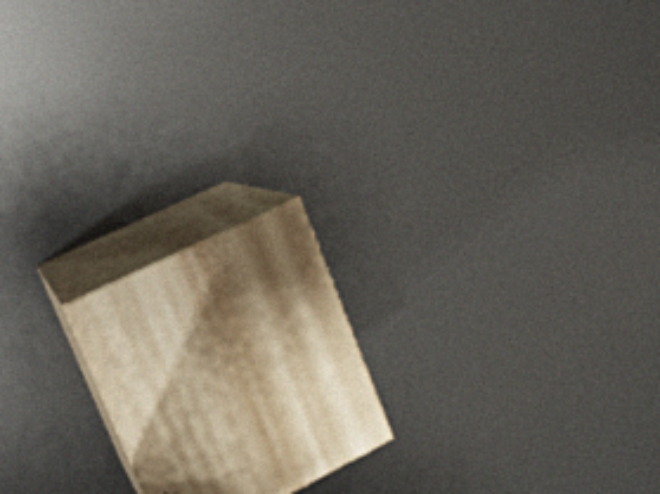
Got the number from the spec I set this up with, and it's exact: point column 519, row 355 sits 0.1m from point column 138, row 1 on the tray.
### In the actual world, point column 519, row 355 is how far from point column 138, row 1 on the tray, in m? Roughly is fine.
0.1m.

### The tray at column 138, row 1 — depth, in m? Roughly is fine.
0.15m.

